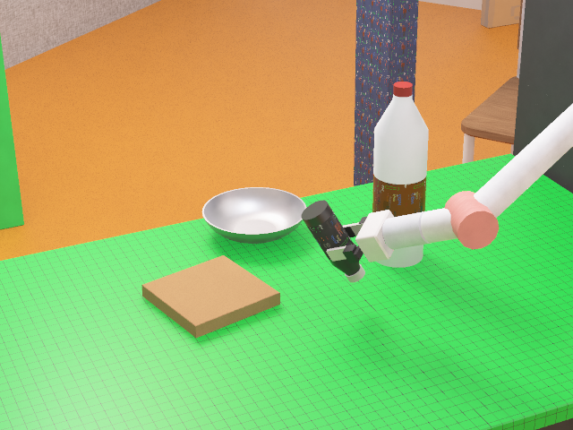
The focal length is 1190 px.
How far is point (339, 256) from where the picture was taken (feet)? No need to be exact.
I'd estimate 6 feet.

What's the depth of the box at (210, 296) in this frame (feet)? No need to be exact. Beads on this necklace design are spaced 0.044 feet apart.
Maybe 6 feet.

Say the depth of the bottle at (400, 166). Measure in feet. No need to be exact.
Depth: 6 feet.

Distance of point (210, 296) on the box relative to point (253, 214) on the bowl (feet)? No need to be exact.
I'd say 1 foot.

